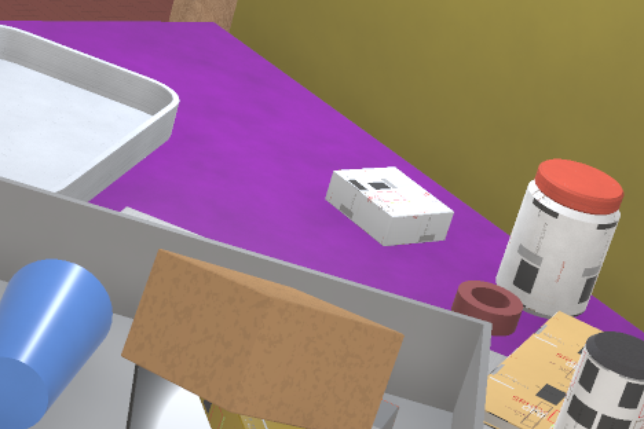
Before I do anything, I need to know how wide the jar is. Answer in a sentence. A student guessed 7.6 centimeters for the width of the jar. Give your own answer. The span of the jar from edge to edge is 7.5 centimeters.
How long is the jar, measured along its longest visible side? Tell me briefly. Along its longest axis, the jar measures 12.6 centimeters.
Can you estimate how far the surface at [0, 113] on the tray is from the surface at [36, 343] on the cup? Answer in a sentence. Measured in 3D, the distance from the surface at [36, 343] on the cup to the surface at [0, 113] on the tray is 47.2 centimeters.
